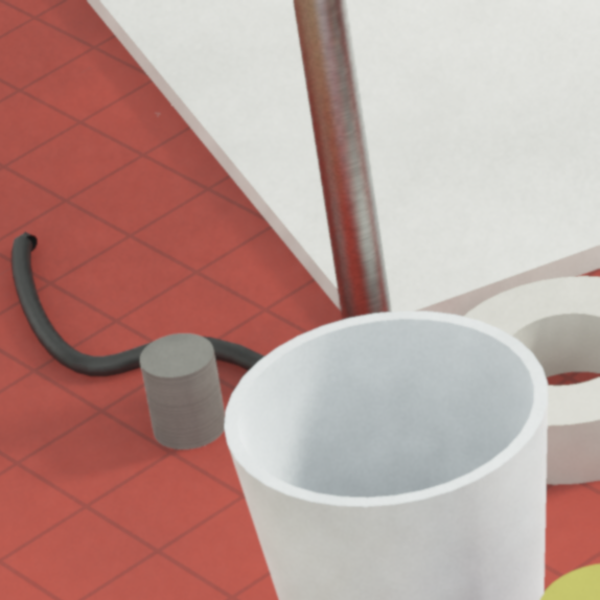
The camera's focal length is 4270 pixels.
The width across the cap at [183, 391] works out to 0.019 m.
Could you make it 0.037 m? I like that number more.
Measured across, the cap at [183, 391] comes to 0.019 m.
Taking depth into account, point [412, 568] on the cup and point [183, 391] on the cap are 0.178 m apart.
